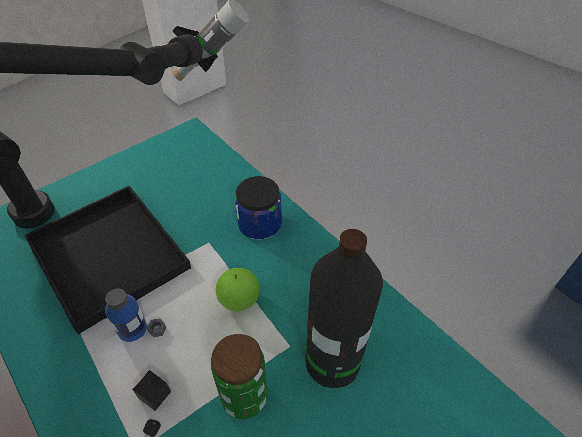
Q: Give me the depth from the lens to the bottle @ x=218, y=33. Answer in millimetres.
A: 1036 mm
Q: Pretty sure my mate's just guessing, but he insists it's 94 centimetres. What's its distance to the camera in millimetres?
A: 1036 mm
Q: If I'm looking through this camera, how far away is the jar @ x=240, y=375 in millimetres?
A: 578 mm
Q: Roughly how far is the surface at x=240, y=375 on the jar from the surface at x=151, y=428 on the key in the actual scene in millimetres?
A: 194 mm
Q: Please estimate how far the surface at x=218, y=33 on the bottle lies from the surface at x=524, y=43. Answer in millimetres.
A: 2825 mm
